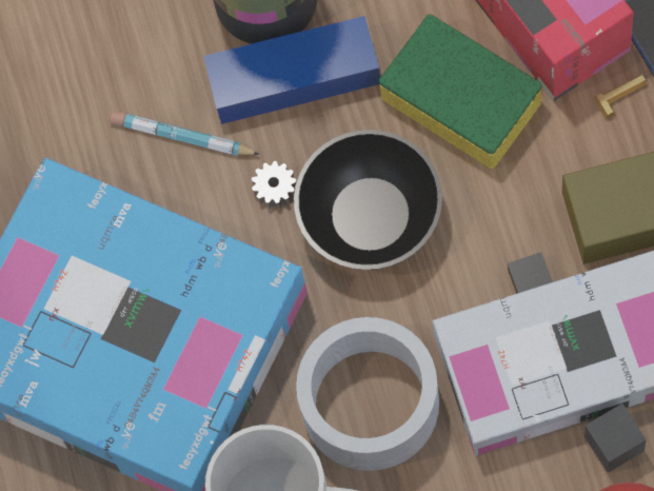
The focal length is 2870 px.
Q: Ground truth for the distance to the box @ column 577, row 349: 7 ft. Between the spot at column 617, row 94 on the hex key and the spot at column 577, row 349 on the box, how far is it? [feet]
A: approx. 0.7 ft
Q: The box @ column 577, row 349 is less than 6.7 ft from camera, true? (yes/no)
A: no
